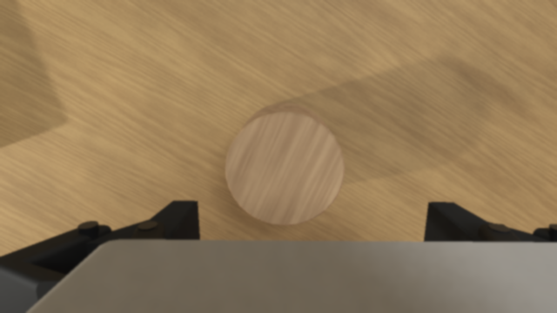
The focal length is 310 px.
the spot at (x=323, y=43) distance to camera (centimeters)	16.5
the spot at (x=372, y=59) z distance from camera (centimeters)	16.7
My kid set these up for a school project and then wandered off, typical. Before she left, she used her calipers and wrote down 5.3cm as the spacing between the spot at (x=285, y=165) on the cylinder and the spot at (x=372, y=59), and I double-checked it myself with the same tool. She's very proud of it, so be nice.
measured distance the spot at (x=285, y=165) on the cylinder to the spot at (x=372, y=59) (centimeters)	5.3
